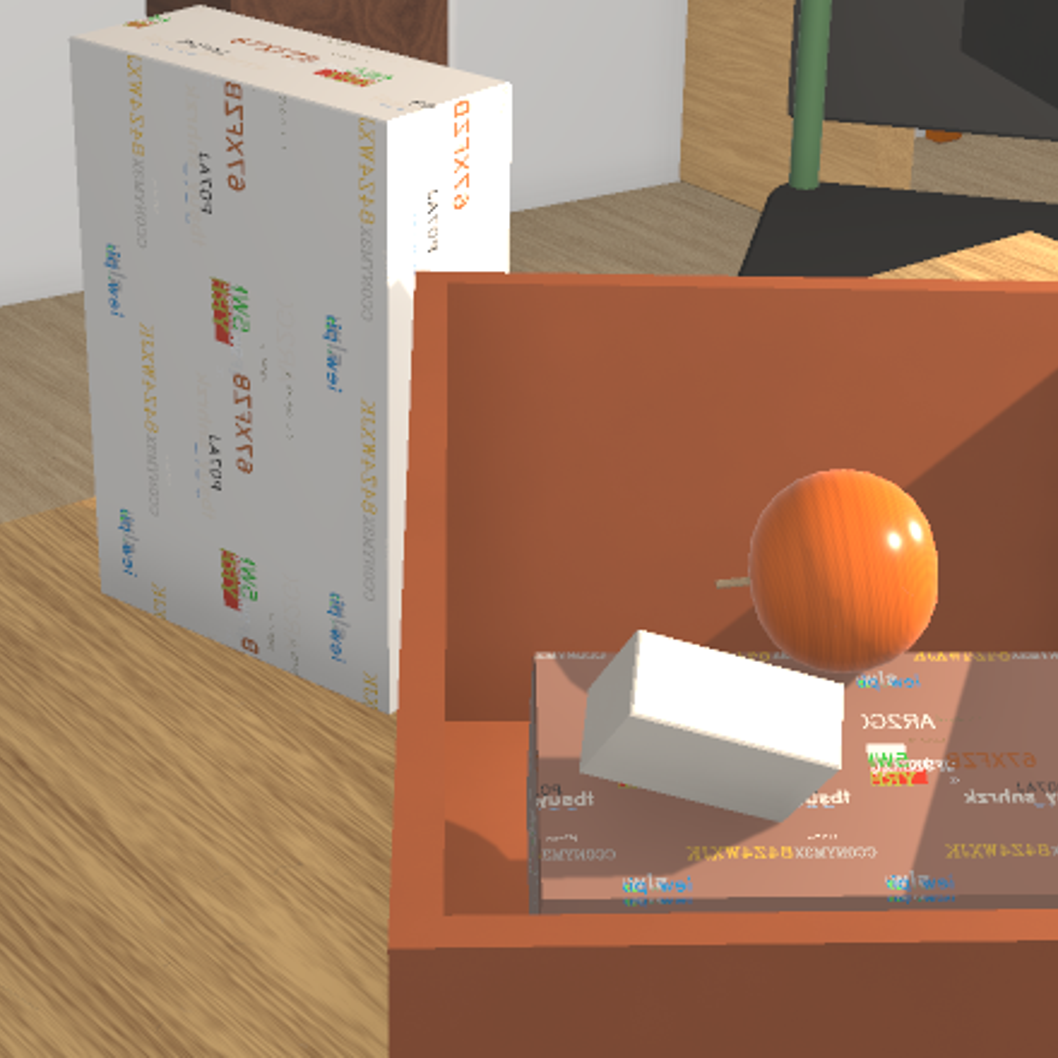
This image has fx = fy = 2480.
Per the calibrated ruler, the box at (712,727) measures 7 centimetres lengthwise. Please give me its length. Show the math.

Actual size ≈ 7.0 cm (from the question)
Answer: 7.0 cm
